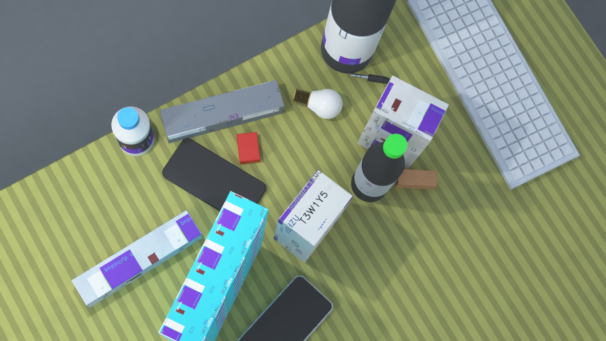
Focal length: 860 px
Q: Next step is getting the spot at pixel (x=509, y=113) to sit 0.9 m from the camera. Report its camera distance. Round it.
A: Close to 1.4 m.
